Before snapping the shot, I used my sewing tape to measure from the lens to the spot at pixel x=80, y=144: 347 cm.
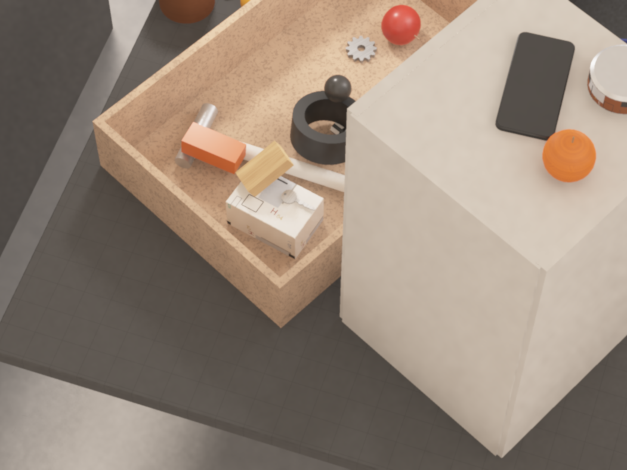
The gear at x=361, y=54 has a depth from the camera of 281 cm.
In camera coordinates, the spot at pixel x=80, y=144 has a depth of 347 cm.
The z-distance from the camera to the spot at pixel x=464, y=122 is 211 cm.
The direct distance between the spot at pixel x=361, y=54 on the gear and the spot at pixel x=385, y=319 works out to 55 cm.
